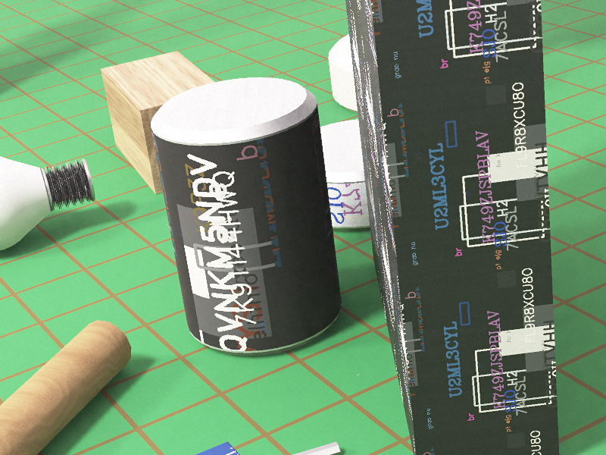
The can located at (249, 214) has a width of 2.8 inches.
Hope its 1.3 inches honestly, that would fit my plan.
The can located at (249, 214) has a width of 2.8 inches.
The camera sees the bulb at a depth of 27.3 inches.
